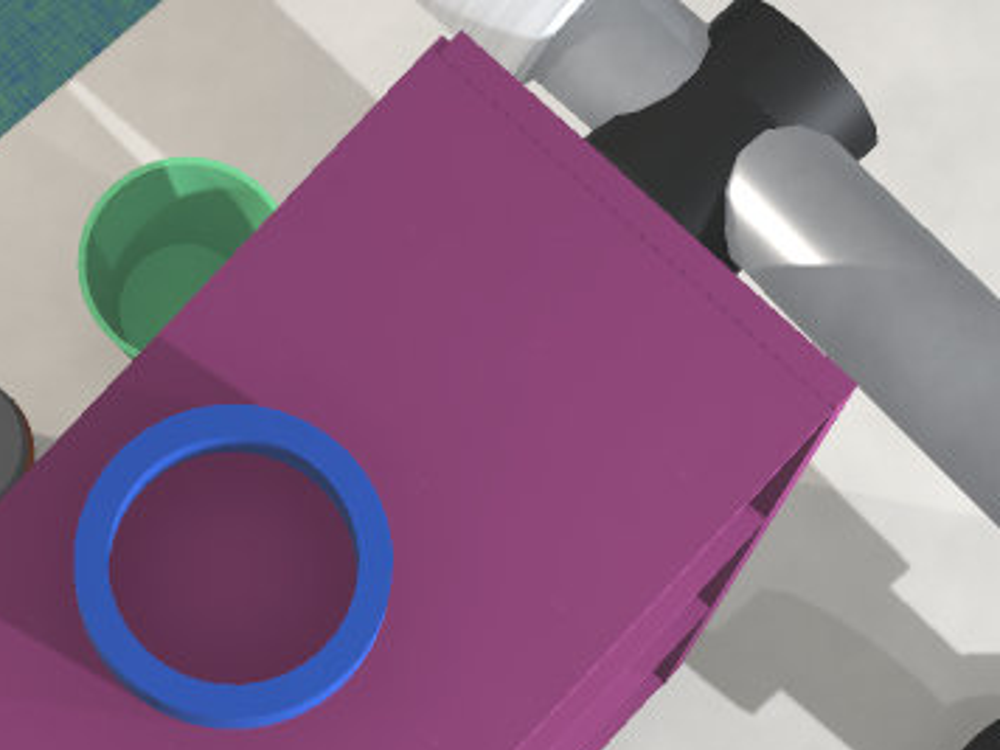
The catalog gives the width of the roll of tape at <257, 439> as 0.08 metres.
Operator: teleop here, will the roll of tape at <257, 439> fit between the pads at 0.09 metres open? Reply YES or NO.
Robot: YES.
